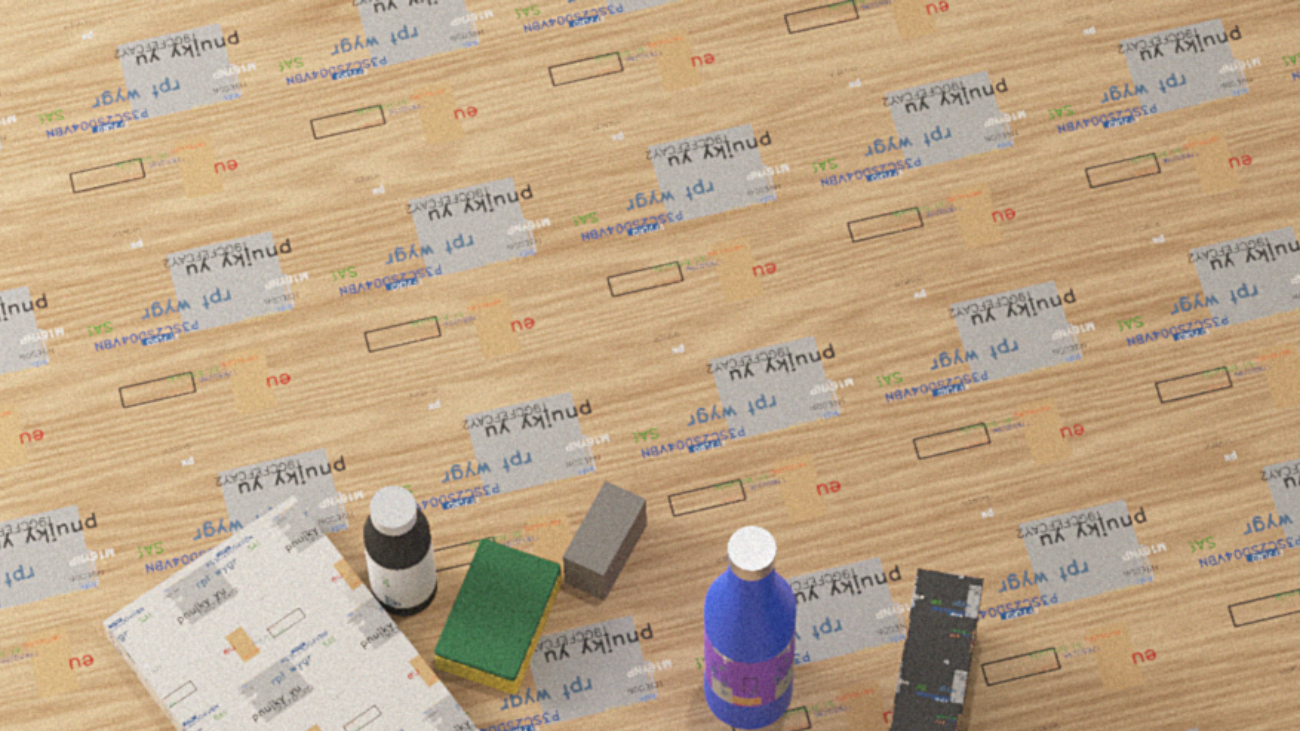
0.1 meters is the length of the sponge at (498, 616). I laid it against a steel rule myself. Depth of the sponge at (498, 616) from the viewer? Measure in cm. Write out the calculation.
Real size = 10.0 cm (your figure)
Opposite edges: (472, 679), (524, 552)
Apparent size = √((524 - 472)² + (679 - 552)²) = 137 px
Focal length ≈ 4590 px
Distance = focal length · real size / apparent size = 4590 · 10.0 / 137 = 335.0 cm
